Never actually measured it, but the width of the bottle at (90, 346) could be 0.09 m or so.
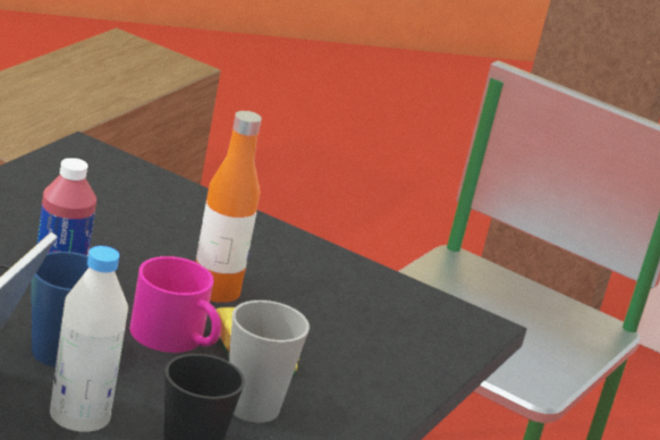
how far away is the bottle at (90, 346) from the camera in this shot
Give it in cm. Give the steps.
Actual size ≈ 6.2 cm
Edges: (60, 334), (121, 343)
Apparent size = √((121 - 60)² + (343 - 334)²) = 62 px
Focal length ≈ 1680 px
Distance = focal length · actual size / apparent size = 1680 · 6.2 / 62 = 168.0 cm
